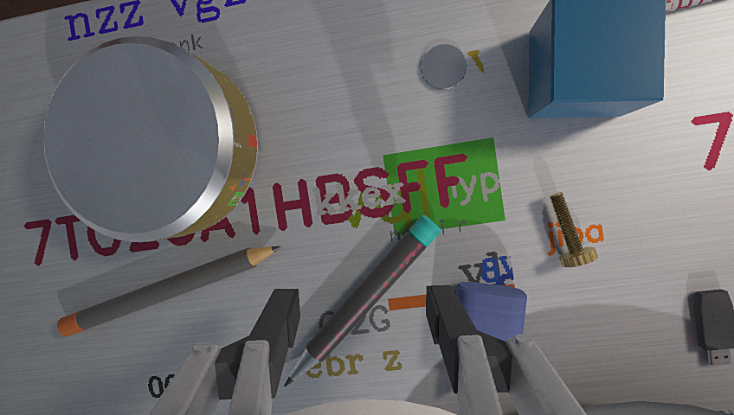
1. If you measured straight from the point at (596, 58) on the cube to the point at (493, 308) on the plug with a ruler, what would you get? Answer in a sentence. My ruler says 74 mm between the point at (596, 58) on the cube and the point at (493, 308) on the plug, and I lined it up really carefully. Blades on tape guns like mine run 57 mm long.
Taking depth into account, the point at (596, 58) on the cube and the point at (493, 308) on the plug are 74 mm apart.
